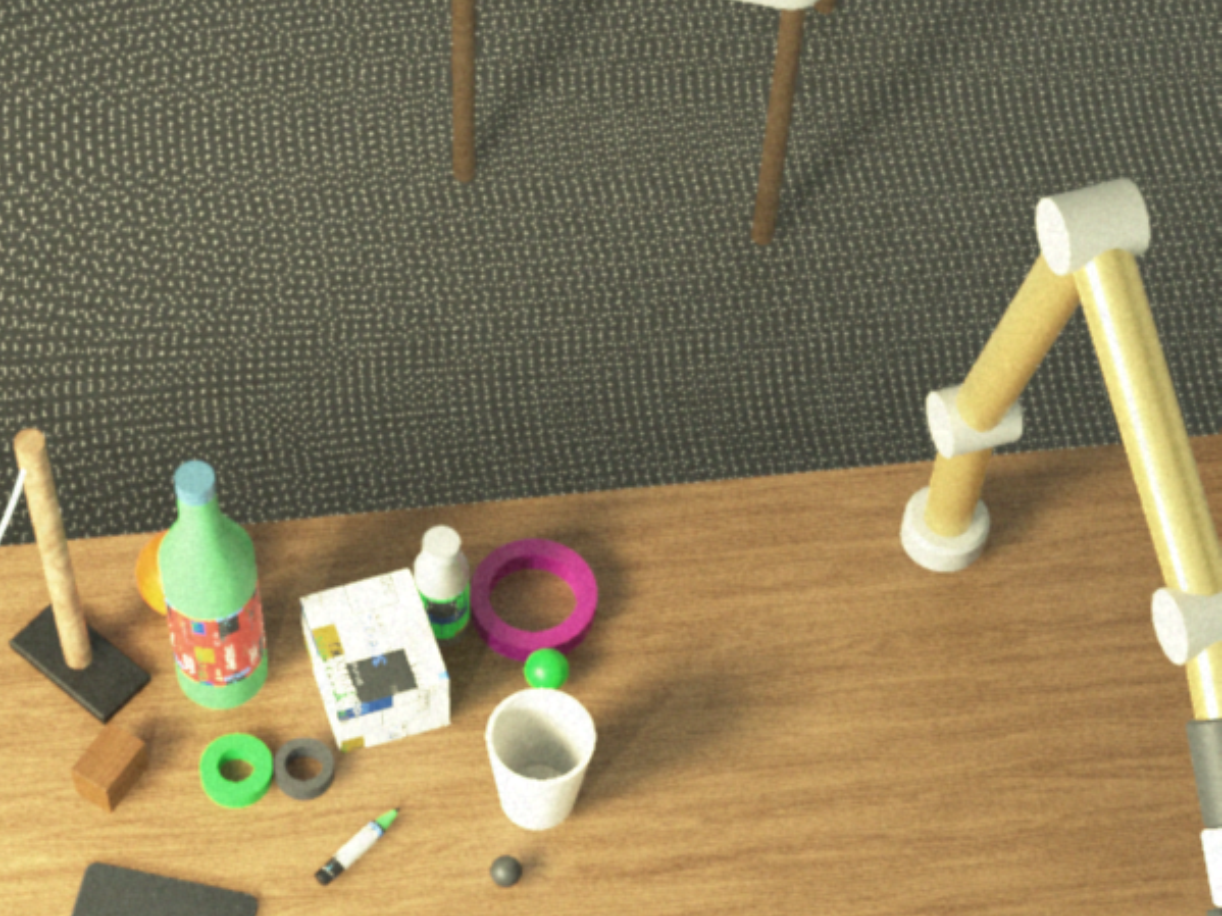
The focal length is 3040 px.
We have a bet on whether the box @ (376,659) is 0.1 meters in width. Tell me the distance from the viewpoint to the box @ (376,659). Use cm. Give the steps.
True size ≈ 10.0 cm
Edges: (317, 677), (435, 643)
Size in the image = √((435 − 317)² + (677 − 643)²) = 123 px
Distance from the camera = focal length × true size / size in the image = 3040 × 10.0 / 123 = 247.2 cm
